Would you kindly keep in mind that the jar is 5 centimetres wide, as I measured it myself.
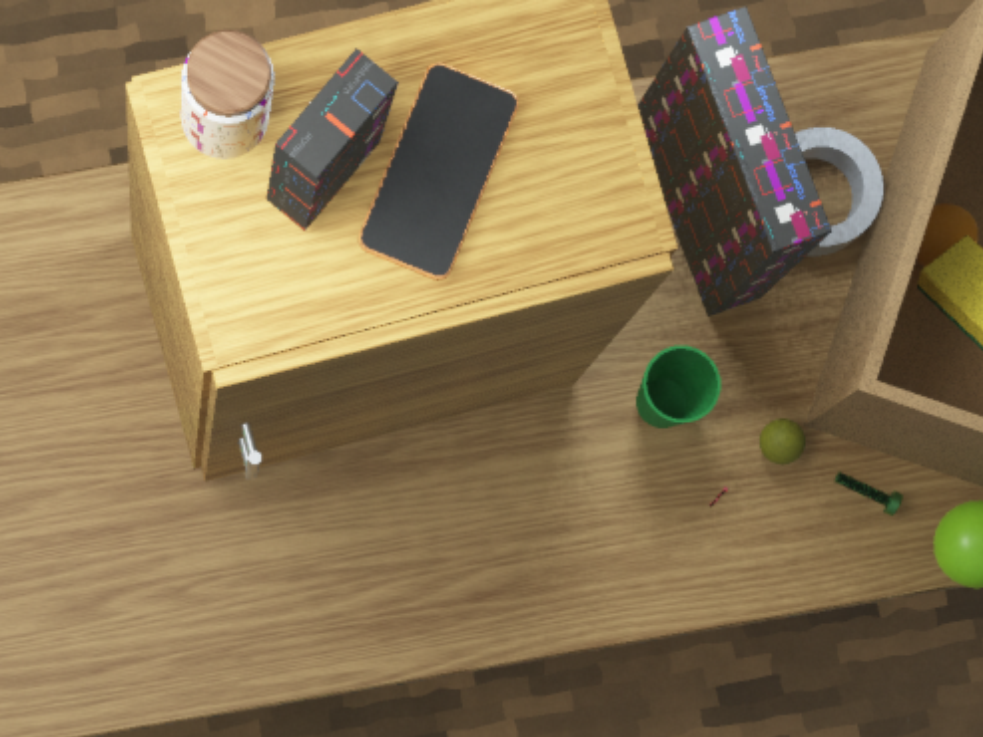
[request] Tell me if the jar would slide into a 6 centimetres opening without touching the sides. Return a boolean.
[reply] true
